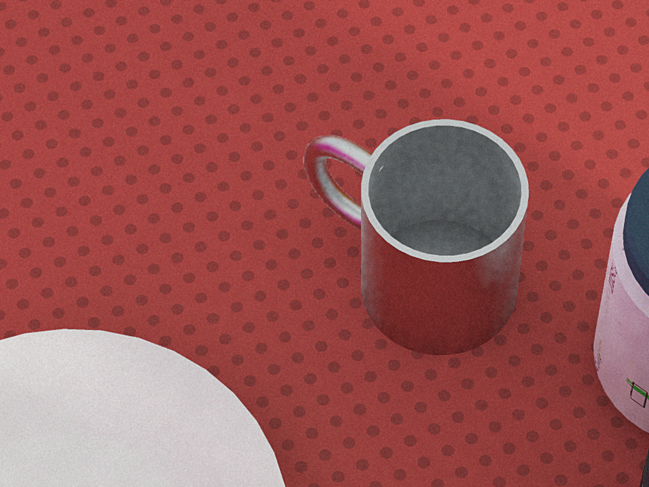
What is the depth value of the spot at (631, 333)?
975mm
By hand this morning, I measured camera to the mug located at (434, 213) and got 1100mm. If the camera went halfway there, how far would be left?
550mm
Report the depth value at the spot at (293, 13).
1170mm
